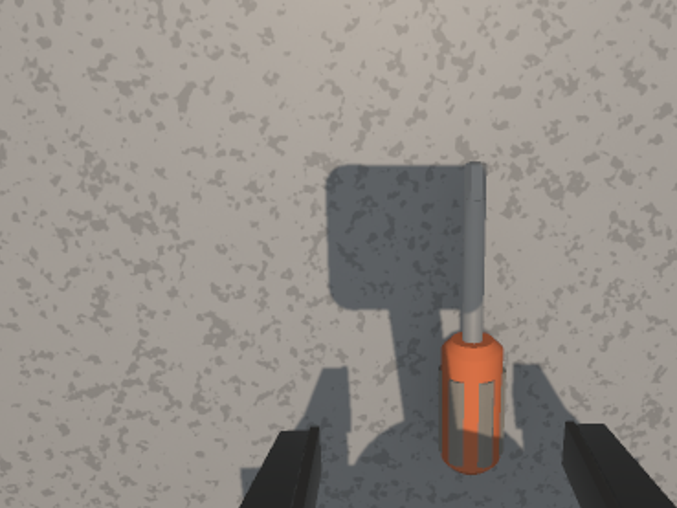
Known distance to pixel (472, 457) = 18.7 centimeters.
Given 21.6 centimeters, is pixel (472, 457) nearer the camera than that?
Yes

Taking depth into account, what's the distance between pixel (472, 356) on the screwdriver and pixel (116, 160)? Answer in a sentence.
In the real scene, pixel (472, 356) on the screwdriver and pixel (116, 160) are separated by 11.7 centimeters, point to point.

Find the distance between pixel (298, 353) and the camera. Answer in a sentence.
Relative to the camera, pixel (298, 353) sits at a depth of 20.3 centimeters.

